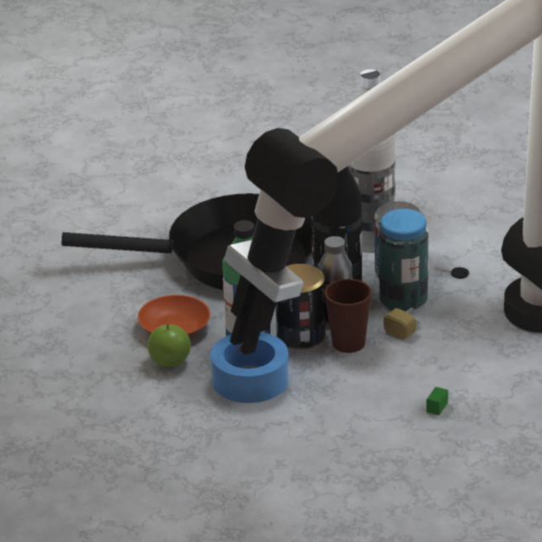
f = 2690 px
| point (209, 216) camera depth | 430cm. |
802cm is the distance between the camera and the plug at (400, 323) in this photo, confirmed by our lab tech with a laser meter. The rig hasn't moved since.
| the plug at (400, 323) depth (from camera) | 802cm. |
